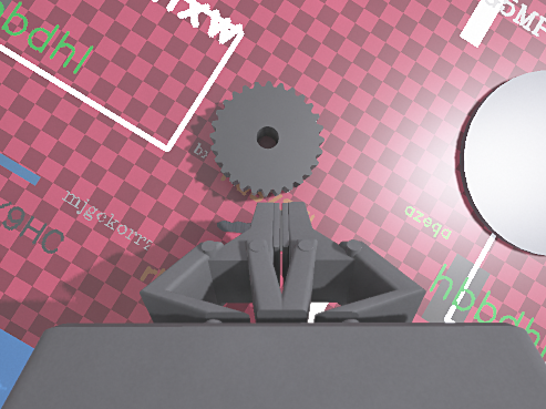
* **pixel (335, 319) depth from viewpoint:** 92 mm
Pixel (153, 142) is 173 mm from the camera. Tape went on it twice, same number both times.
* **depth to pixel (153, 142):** 173 mm
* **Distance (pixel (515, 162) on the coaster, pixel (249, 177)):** 141 mm
